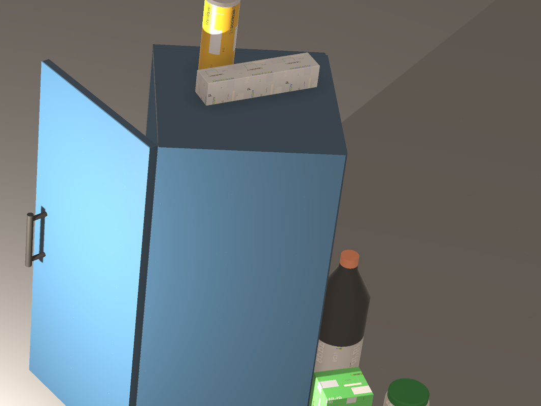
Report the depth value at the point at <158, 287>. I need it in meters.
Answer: 2.83
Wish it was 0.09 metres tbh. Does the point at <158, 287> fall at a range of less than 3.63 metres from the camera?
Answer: Yes.
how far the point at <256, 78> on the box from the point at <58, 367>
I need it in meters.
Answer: 0.64
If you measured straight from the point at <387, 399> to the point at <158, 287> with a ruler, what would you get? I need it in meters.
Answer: 0.49
